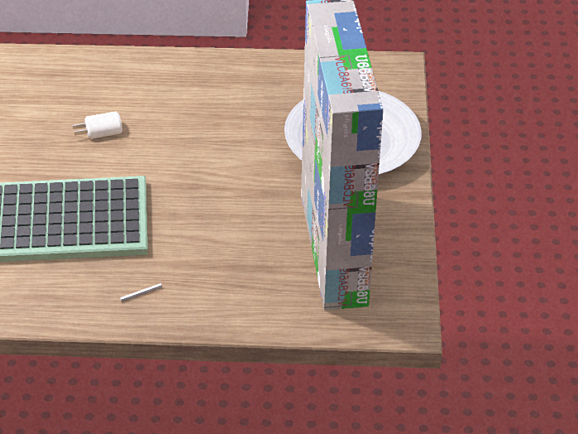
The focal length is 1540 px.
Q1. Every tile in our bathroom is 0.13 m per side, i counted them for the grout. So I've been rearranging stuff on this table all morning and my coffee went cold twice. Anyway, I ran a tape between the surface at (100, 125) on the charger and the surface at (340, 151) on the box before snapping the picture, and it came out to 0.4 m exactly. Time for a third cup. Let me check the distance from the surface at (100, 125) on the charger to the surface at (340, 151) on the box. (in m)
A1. It comes to 0.4 m.

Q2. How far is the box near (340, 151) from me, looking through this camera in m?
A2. Depth: 1.4 m.

